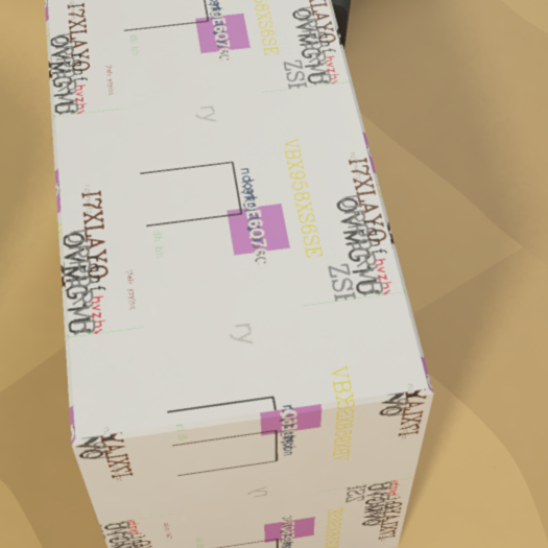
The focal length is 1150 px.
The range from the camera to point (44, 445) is 27.8 centimetres.
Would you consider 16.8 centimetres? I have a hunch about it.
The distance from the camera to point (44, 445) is 27.8 centimetres.
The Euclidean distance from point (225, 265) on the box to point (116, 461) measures 4.1 centimetres.
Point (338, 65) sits 24.2 centimetres from the camera.
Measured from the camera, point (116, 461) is 20.2 centimetres away.
